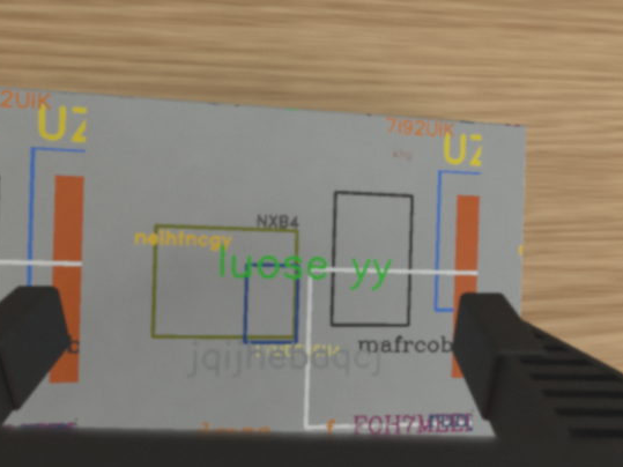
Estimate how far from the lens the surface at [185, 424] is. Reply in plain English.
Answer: It's roughly 11.7 centimeters from the lens.
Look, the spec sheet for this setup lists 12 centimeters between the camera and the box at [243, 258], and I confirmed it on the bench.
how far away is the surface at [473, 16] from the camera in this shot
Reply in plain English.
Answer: That's 16.7 centimeters.
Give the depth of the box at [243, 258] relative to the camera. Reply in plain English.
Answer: It's 12 centimeters away.
